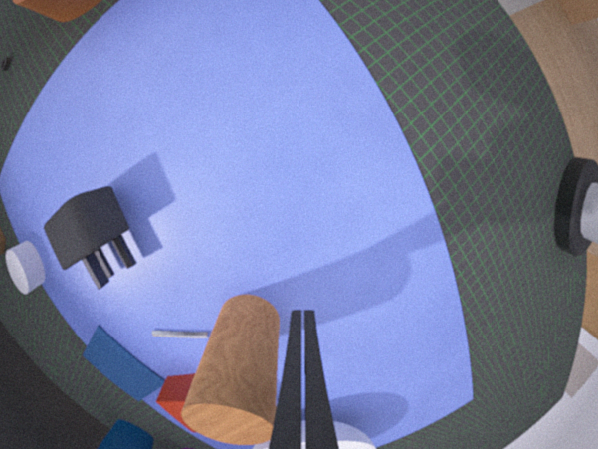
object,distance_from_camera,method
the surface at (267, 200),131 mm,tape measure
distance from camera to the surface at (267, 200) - 131 mm
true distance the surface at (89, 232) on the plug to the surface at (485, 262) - 260 mm
